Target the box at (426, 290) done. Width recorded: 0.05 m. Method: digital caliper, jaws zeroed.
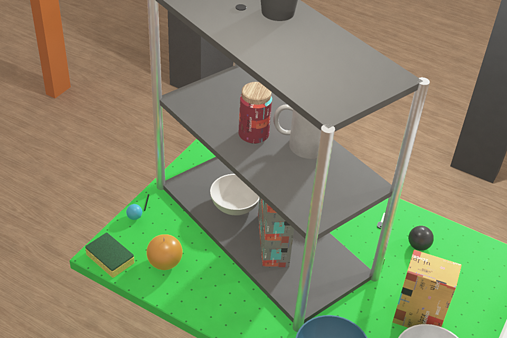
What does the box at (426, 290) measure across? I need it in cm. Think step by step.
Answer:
Actual size = 5.0 cm (as stated)
No estimate is needed, so the answer is 5.0 cm.
